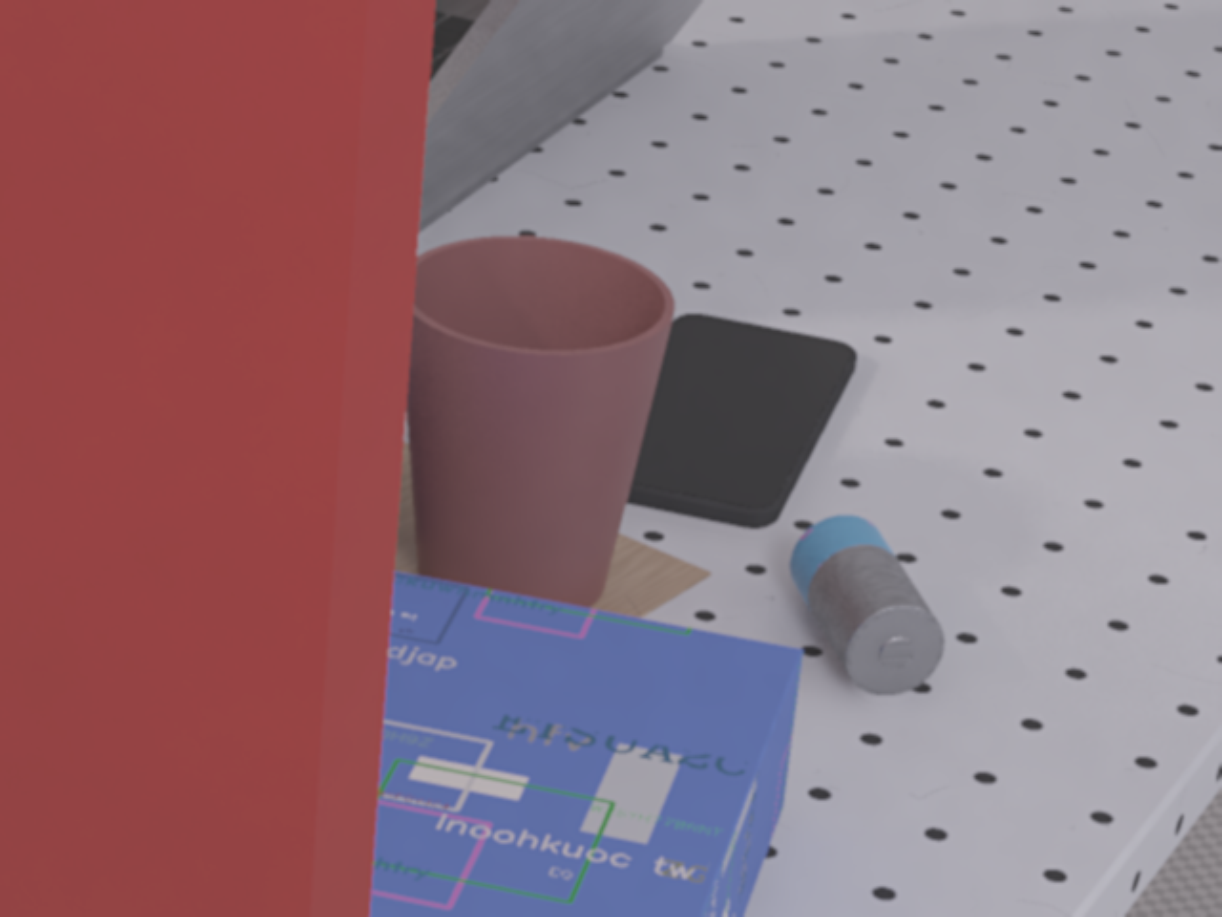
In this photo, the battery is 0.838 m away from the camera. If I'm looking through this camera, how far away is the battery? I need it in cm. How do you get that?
Distance = 83.8 cm (given)
So the depth is 83.8 cm.
